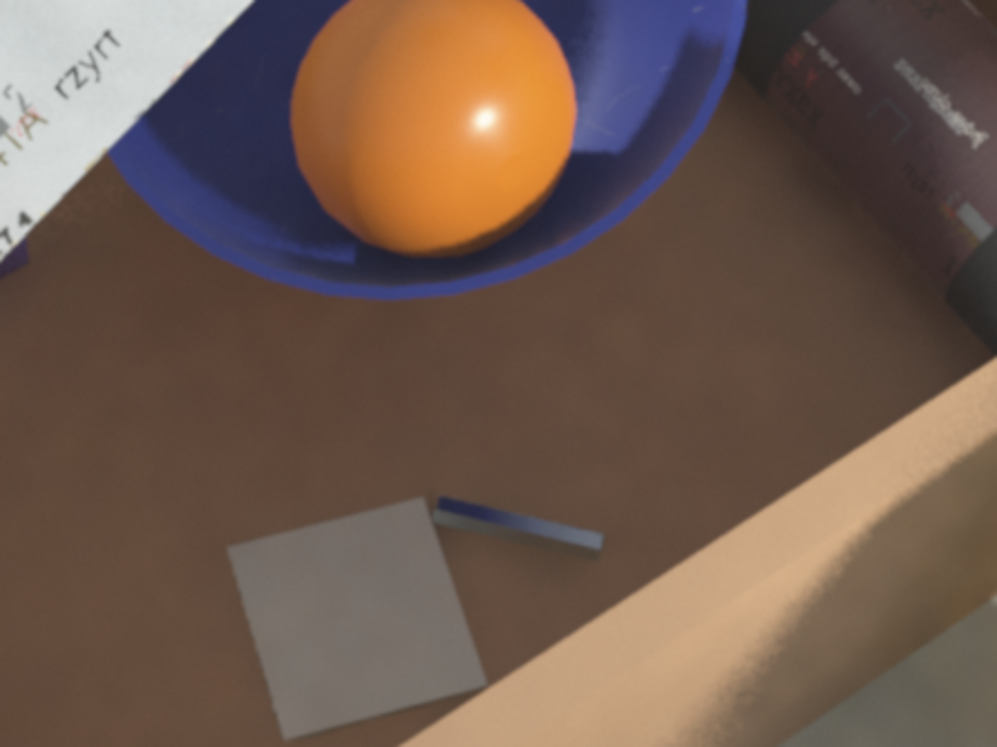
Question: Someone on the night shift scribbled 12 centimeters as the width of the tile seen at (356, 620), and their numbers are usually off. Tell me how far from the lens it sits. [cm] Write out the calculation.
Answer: Physical span ≈ 5.3 cm
Opposite edges: (255, 646), (453, 592)
Span in pixels = sqrt((453 - 255)^2 + (646 - 592)^2) = 205 px
Focal length ≈ 2510 px
Depth = focal length * physical span / span in pixels = 2510 * 5.3 / 205 = 64.9 cm
